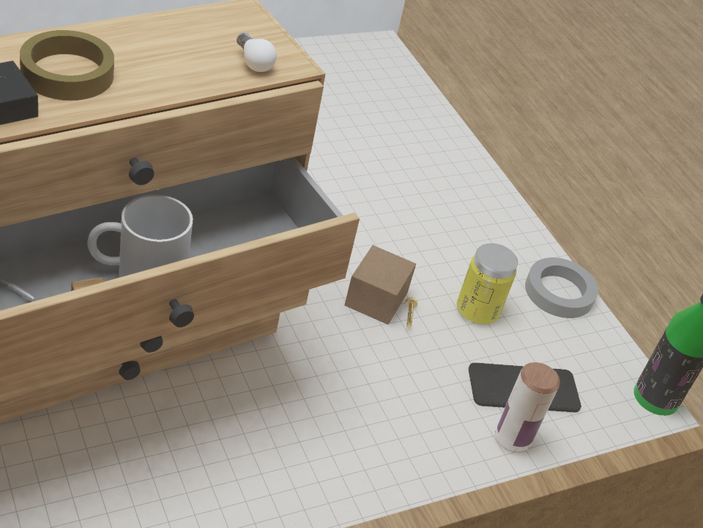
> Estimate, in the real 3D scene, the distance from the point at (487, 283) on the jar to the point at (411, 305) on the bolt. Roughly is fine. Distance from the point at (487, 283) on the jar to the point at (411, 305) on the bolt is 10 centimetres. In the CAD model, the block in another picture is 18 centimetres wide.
10 centimetres.
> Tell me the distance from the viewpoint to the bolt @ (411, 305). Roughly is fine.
Approximately 132 centimetres.
